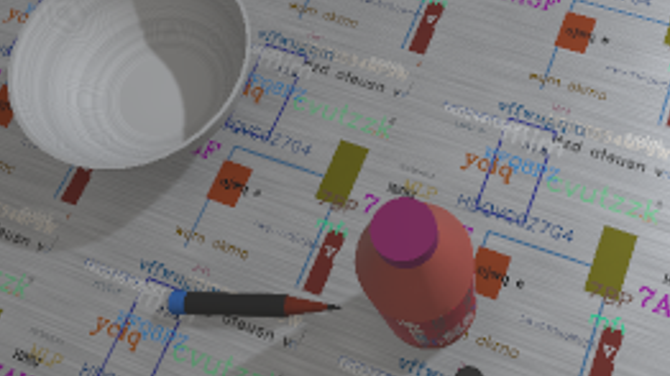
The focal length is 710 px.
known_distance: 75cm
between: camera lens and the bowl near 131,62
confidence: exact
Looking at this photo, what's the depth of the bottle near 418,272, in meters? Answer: 0.436 metres
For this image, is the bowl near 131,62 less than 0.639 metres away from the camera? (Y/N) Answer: N
